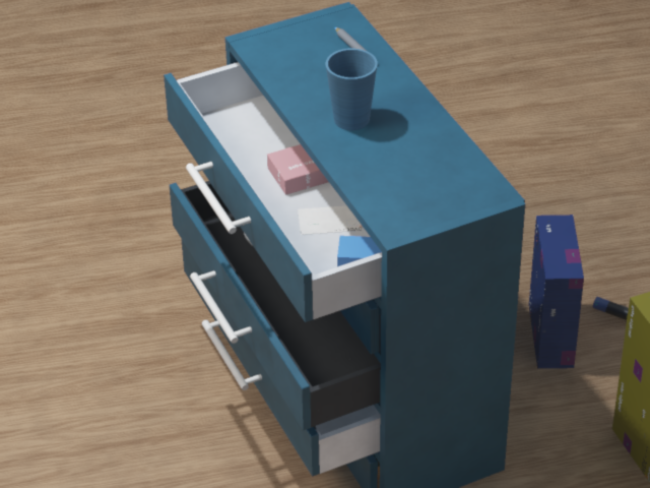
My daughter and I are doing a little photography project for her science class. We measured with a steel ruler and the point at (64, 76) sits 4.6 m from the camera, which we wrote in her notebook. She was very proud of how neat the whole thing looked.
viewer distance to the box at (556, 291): 3.7 m
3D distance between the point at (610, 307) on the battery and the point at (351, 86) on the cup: 1 m
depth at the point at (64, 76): 4.6 m
